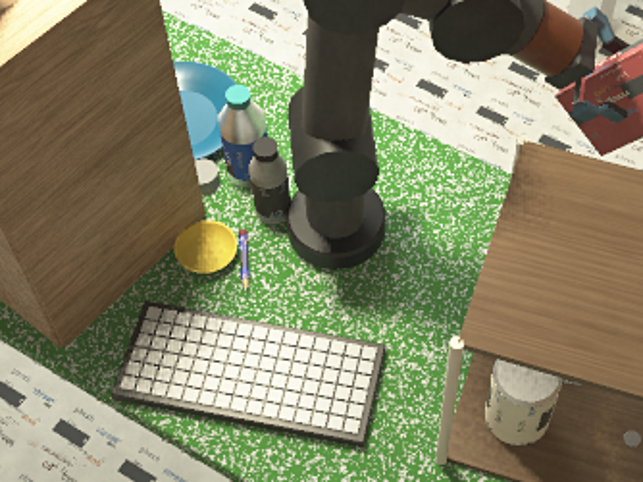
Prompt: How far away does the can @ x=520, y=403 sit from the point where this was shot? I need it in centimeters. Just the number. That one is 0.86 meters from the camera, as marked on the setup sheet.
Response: 86

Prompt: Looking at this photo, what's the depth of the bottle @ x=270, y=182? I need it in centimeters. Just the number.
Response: 101.1

